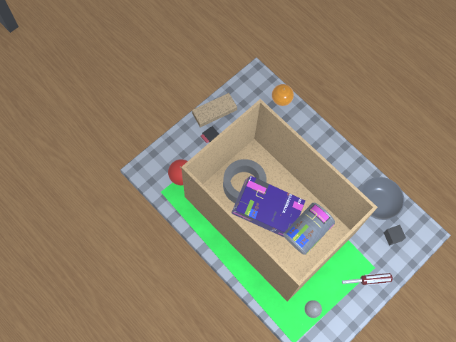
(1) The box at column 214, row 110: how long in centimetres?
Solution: 12 cm
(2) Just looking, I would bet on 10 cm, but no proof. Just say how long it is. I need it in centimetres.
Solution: 12 cm
